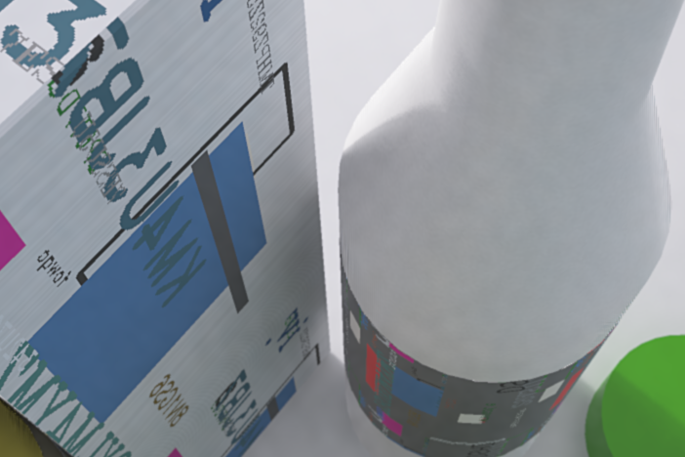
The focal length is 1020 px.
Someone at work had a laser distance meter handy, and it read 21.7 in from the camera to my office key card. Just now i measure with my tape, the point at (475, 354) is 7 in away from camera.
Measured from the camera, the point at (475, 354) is 7 in away.
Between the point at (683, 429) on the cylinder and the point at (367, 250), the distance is 5.8 in.
